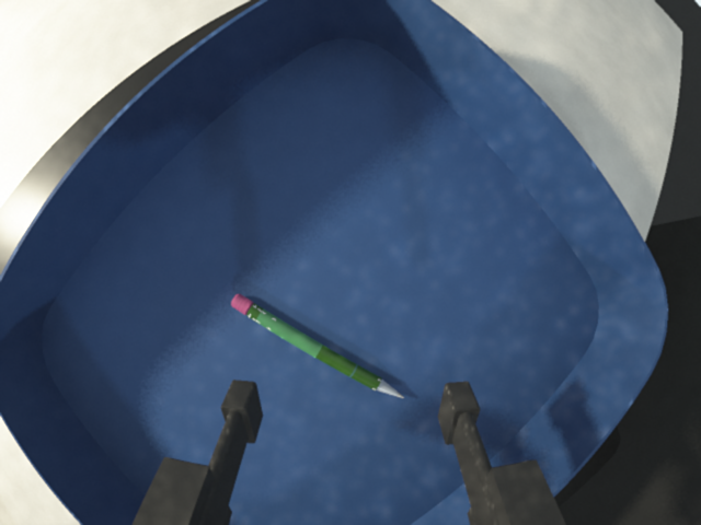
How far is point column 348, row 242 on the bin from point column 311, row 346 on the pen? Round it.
5 cm
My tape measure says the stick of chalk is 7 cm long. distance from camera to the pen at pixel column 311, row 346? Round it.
16 cm
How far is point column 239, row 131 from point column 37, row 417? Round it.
21 cm
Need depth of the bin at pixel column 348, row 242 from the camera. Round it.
17 cm
